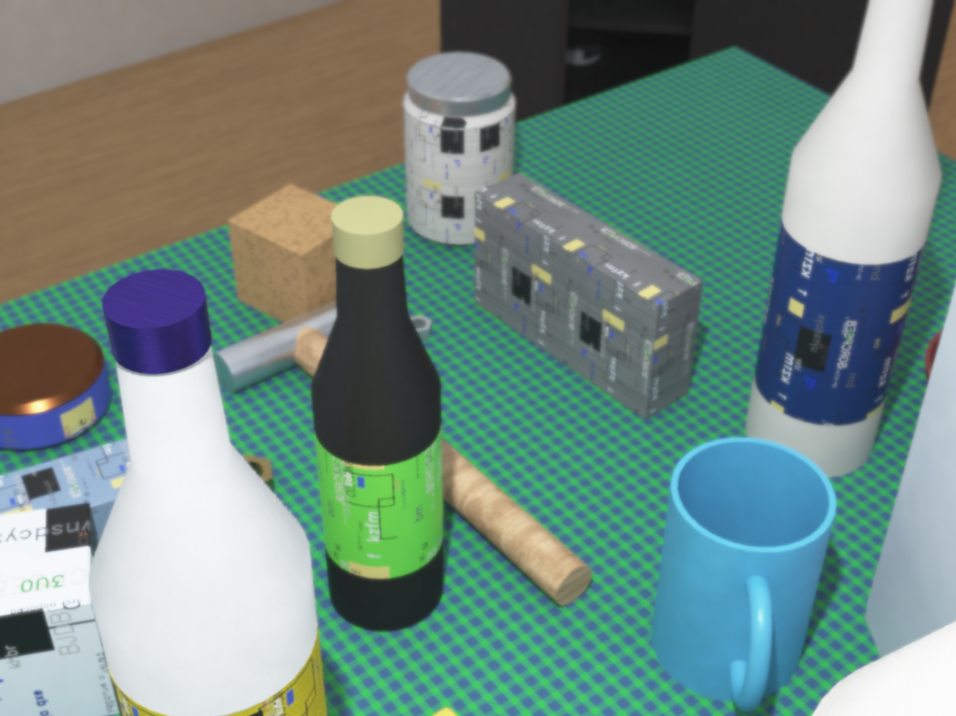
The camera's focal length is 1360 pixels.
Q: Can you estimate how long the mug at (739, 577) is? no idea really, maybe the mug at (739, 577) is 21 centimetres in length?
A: 12.7 centimetres
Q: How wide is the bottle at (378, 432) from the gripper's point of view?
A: 5.8 centimetres
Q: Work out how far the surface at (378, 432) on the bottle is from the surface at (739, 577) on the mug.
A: 17.4 centimetres
